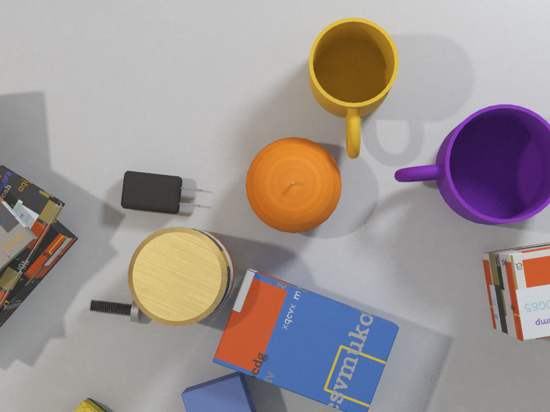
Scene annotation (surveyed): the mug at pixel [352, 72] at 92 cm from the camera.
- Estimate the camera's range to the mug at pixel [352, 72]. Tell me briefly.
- That's given as 92 cm.
